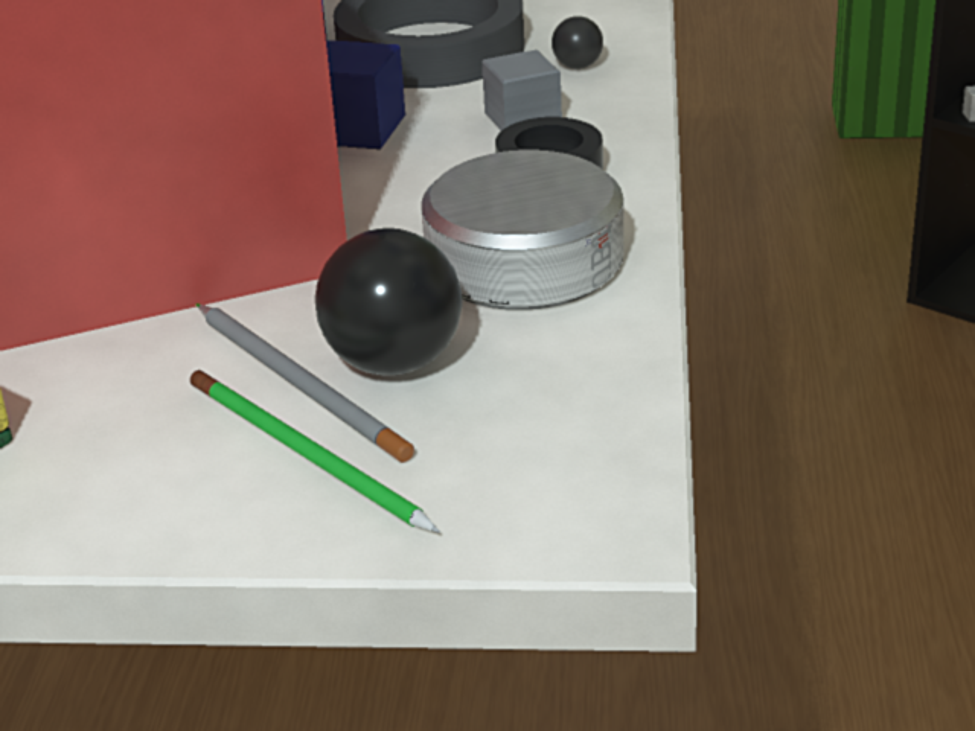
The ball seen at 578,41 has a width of 2.6 centimetres.
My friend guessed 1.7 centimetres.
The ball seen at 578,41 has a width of 2.6 centimetres.
